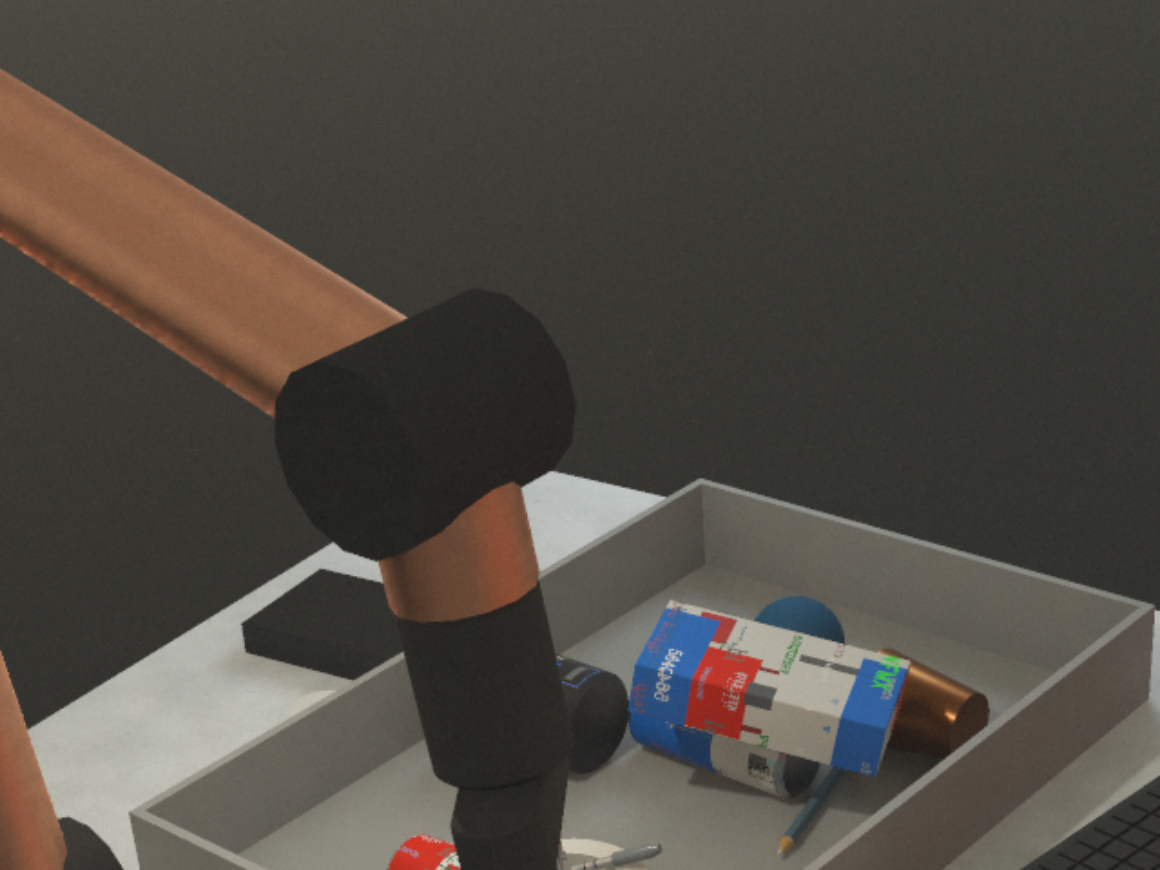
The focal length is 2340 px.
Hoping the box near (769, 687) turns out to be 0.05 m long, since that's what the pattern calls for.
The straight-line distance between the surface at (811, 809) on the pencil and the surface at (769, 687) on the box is 0.09 m.
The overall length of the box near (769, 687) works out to 0.17 m.
